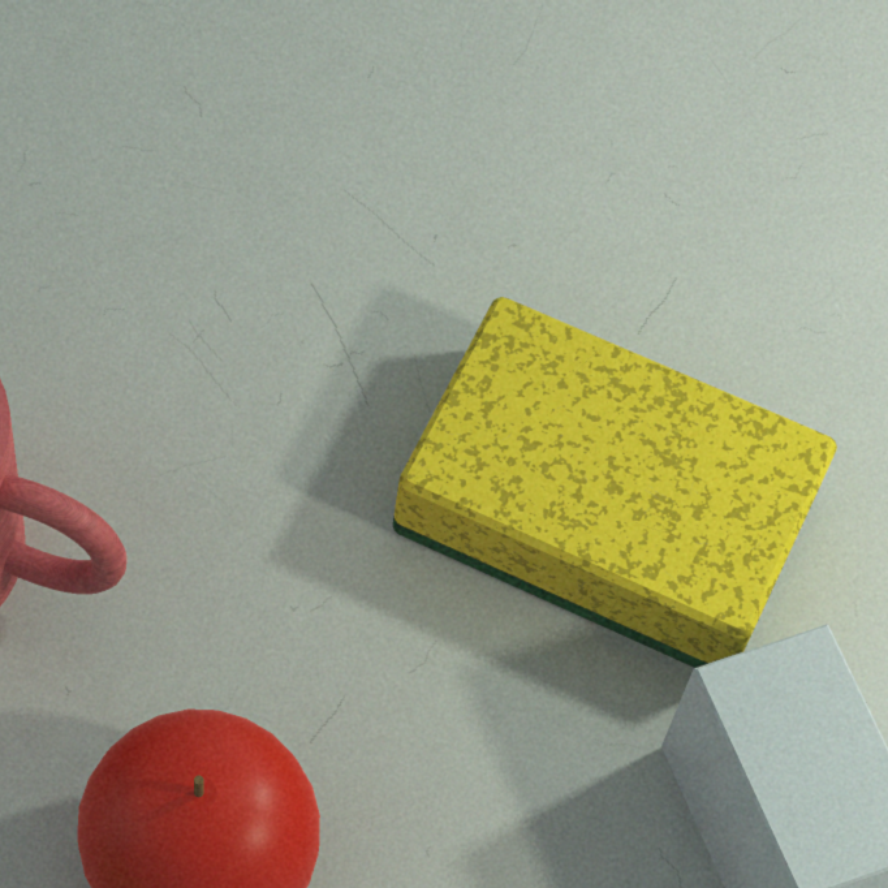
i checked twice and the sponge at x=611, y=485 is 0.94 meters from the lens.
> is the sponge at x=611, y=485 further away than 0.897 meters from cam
yes
